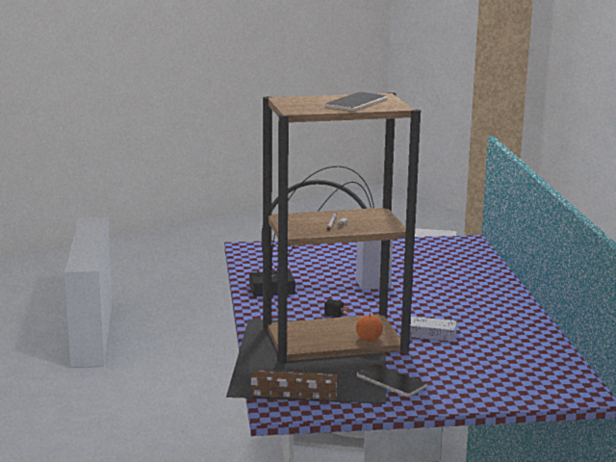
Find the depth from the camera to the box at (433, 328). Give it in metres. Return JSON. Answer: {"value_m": 2.61}
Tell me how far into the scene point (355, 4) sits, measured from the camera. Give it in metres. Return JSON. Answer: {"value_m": 6.19}
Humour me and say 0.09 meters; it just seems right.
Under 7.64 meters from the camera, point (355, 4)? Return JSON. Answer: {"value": true}
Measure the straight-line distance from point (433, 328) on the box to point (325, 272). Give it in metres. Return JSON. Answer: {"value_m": 0.5}
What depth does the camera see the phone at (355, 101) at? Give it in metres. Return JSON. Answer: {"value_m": 2.4}
